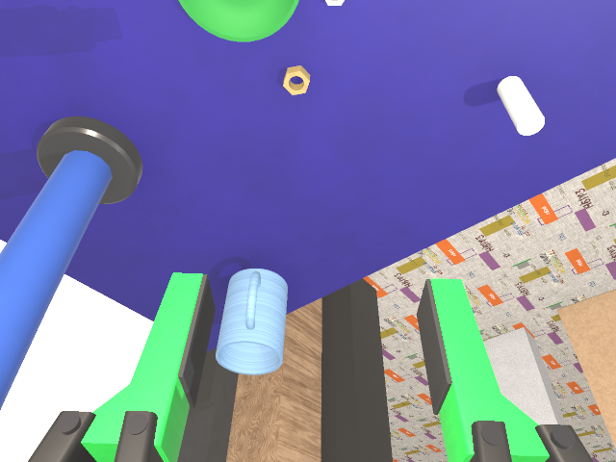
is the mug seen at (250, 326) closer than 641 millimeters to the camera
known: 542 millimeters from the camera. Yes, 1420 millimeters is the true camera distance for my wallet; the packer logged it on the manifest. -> yes
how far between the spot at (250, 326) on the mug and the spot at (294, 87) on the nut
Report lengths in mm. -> Going straight from the spot at (250, 326) on the mug to the spot at (294, 87) on the nut covers 278 millimeters.
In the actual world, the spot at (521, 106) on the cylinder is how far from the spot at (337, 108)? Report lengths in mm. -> The segment joining the spot at (521, 106) on the cylinder and the spot at (337, 108) has a length of 161 millimeters.
